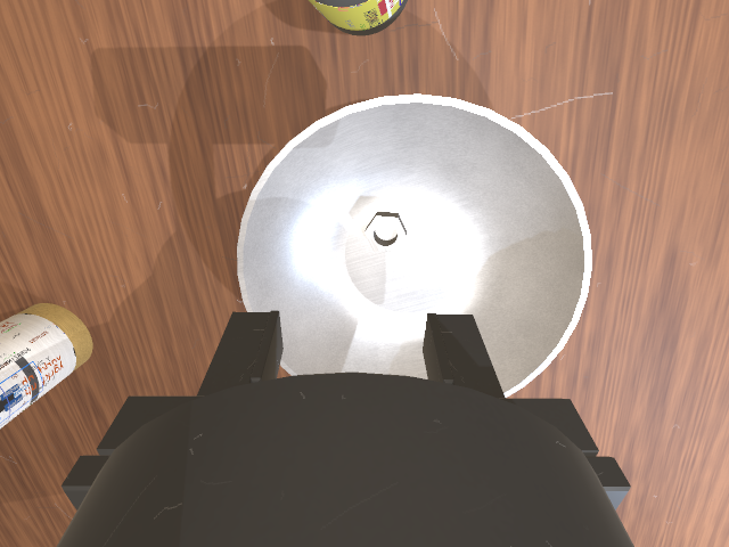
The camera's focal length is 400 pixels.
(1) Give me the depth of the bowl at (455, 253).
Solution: 22 cm.
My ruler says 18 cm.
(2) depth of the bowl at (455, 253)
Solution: From what you told me, 18 cm.
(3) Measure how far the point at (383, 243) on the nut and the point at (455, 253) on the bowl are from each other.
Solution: I get 3.3 cm.
